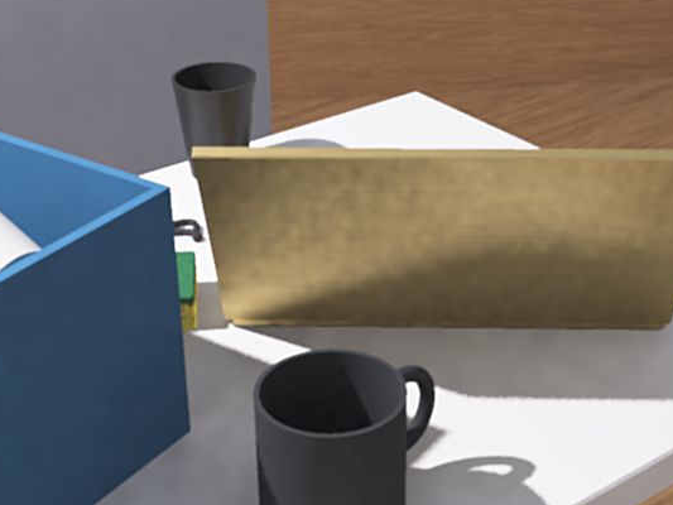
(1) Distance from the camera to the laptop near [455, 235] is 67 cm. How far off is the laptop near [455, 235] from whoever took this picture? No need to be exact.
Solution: 67 cm
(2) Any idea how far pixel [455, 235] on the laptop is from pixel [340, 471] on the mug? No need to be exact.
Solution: 16 cm
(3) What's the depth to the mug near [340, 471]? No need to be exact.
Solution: 56 cm
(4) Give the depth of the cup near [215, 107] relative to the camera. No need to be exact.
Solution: 88 cm
